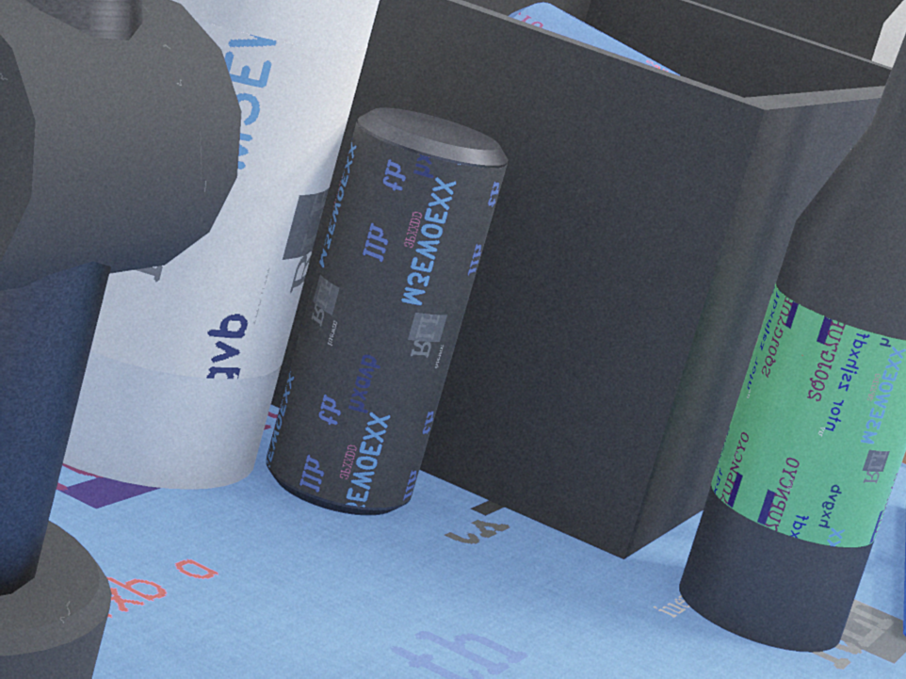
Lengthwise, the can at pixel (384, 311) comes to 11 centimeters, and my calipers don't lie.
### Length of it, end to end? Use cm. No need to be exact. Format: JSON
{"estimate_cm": 11}

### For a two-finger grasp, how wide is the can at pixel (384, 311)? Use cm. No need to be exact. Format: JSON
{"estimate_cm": 4}

